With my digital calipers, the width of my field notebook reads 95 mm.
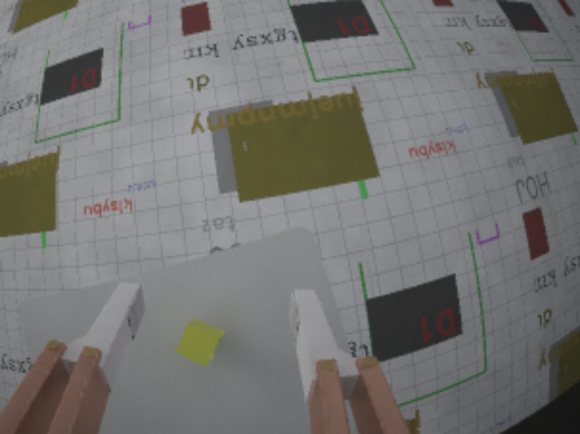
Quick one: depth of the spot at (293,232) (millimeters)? 263 mm.
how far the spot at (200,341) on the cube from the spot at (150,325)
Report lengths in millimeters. 55 mm.
